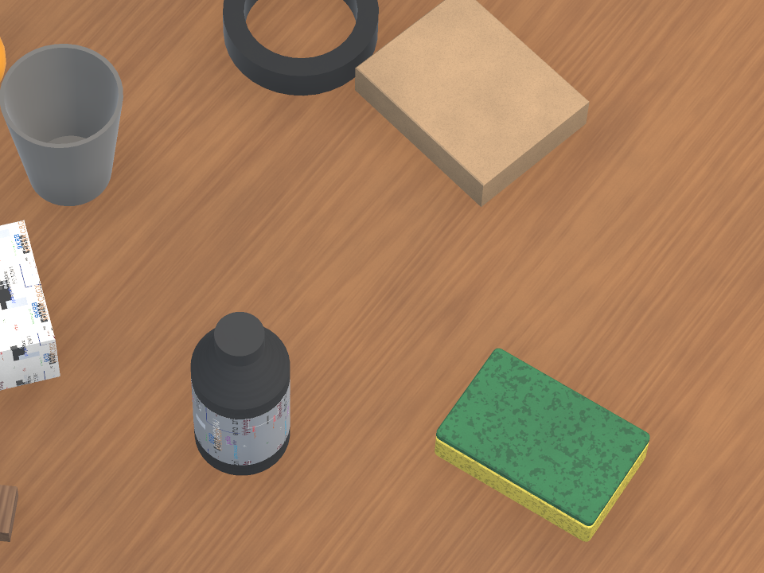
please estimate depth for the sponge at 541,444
197 cm

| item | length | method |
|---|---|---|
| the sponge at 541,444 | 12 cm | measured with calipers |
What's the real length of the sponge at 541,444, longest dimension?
12 cm

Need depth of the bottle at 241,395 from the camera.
197 cm

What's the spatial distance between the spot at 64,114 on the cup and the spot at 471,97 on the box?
28 cm

